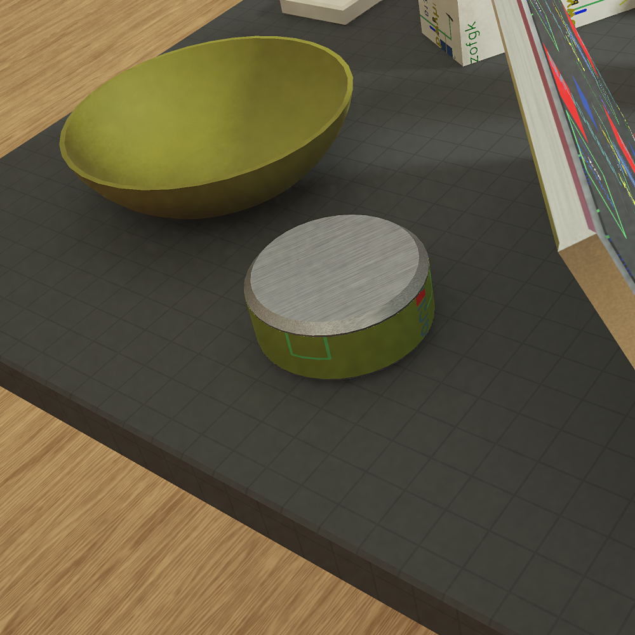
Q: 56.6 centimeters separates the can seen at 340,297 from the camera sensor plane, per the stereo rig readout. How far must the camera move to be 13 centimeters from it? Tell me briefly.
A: That comes to 43.6 centimeters.
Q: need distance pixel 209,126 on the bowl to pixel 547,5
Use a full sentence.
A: In the real scene, pixel 209,126 on the bowl and pixel 547,5 are separated by 41.5 centimeters, point to point.
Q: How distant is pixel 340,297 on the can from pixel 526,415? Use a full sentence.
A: In the real scene, pixel 340,297 on the can and pixel 526,415 are separated by 12.8 centimeters, point to point.
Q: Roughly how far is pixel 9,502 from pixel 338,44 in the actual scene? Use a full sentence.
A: In the real scene, pixel 9,502 and pixel 338,44 are separated by 142.8 centimeters, point to point.
